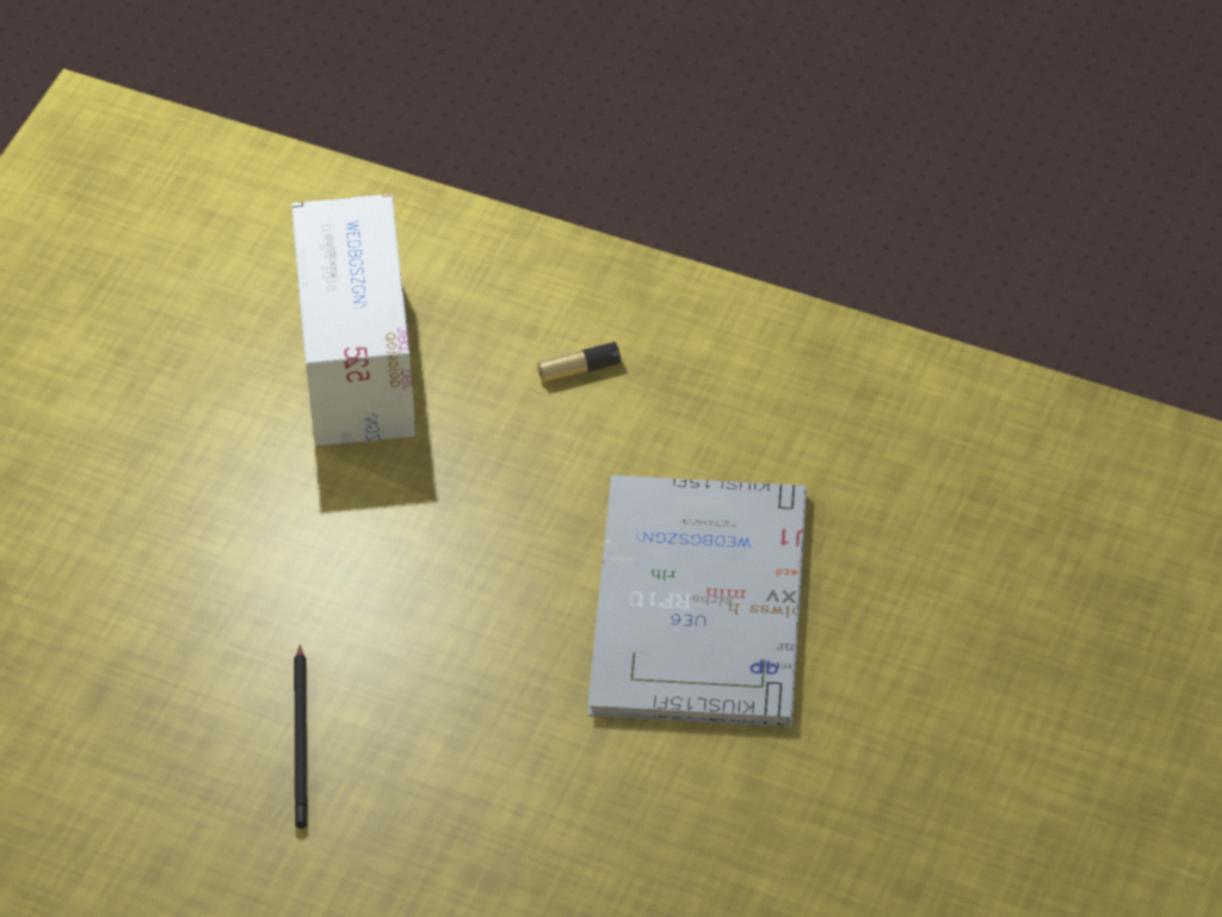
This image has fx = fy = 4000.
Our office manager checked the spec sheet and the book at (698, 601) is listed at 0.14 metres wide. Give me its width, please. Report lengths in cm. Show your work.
Real size ≈ 14.0 cm, as given
Answer: 14.0 cm
